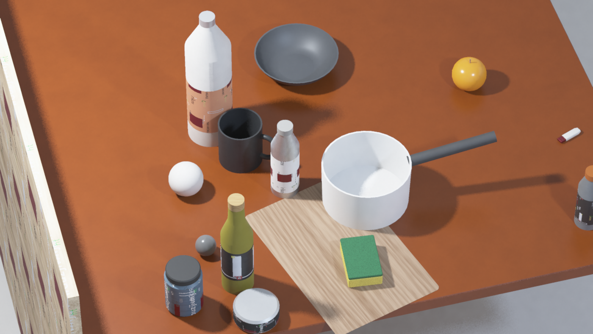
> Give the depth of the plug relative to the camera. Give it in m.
around 5.06 m
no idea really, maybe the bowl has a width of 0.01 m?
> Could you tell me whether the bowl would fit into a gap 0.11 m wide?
no
